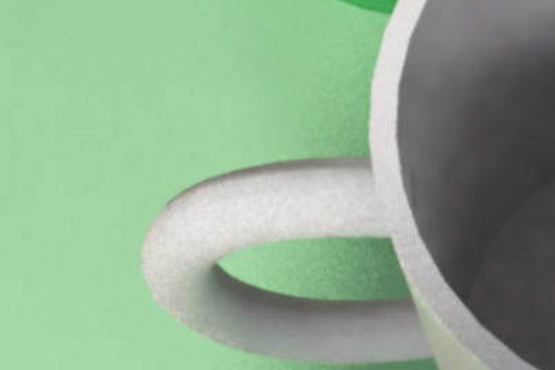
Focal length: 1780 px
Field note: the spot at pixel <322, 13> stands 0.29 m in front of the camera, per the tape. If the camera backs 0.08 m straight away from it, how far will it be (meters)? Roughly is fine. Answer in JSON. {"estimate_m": 0.37}
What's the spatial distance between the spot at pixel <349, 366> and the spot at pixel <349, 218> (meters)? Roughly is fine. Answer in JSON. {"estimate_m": 0.08}
